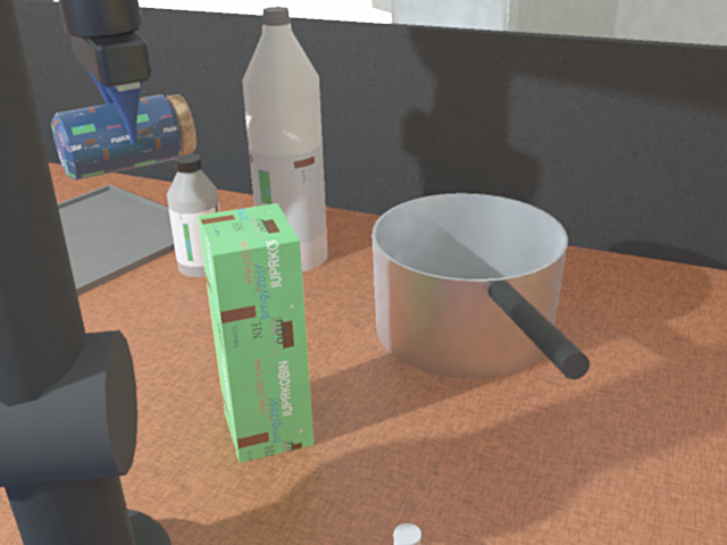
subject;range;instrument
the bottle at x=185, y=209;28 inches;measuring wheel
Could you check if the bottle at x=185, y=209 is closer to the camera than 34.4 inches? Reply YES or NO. YES
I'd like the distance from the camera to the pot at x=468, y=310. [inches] The camera is 22.3 inches from the pot at x=468, y=310.
